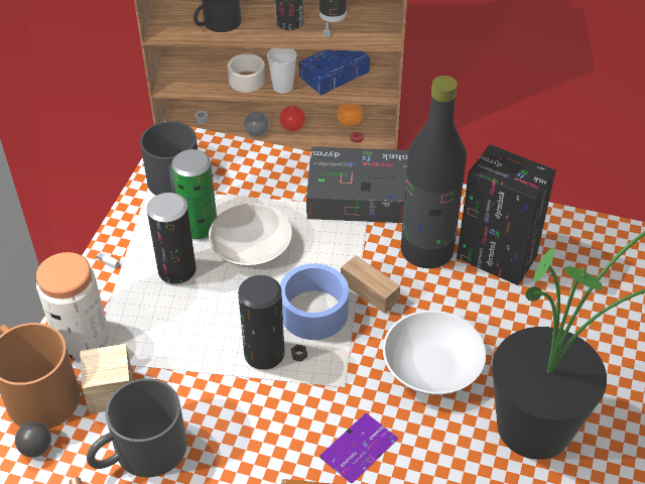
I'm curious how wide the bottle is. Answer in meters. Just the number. 0.07
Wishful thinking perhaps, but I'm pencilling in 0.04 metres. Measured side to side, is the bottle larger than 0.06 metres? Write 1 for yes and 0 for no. 1
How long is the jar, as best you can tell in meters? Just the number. 0.13
